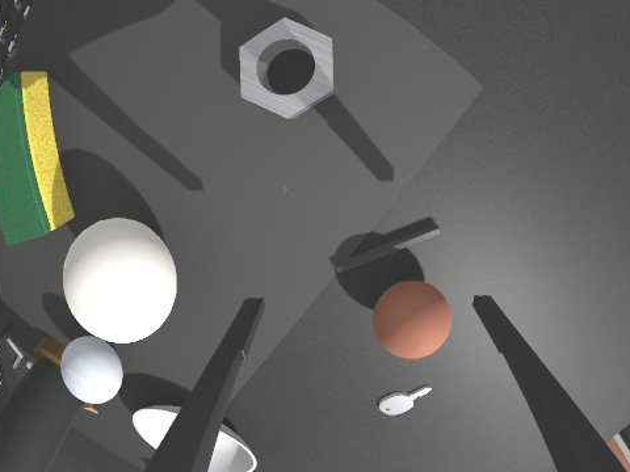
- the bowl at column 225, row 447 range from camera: 0.254m
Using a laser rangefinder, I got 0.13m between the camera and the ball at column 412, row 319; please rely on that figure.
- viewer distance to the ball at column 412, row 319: 0.13m
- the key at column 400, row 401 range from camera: 0.203m
